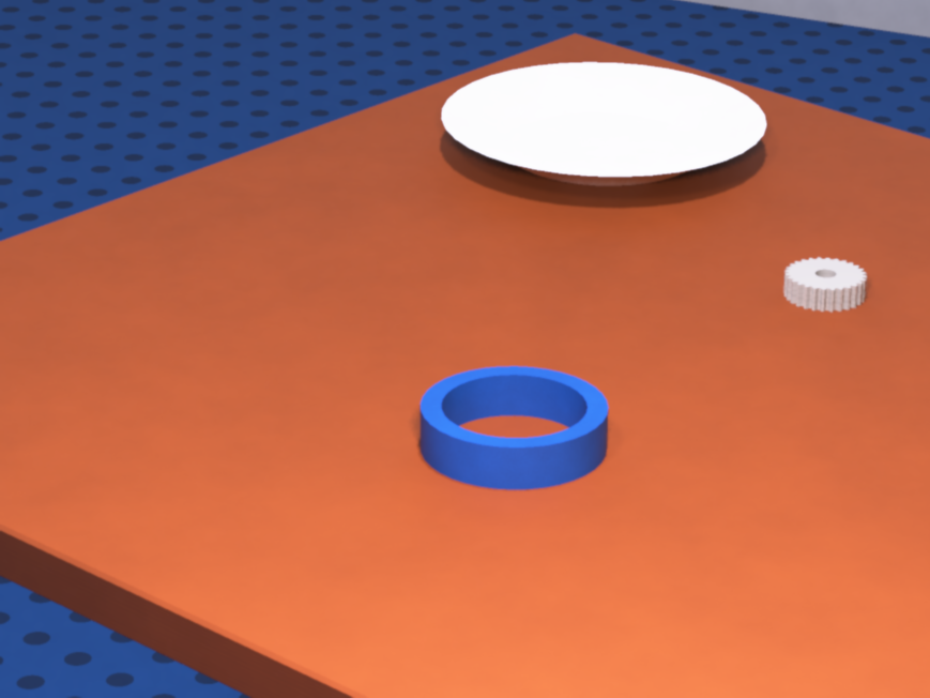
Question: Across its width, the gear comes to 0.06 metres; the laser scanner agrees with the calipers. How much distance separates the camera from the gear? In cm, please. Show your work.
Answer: True size = 6.0 cm (given)
Edges: (785, 282), (865, 287)
Apparent size = sqrt((865 - 785)^2 + (287 - 282)^2) = 80 px
Focal length ≈ 3170 px
Distance = focal length * true size / apparent size = 3170 * 6.0 / 80 = 237.8 cm
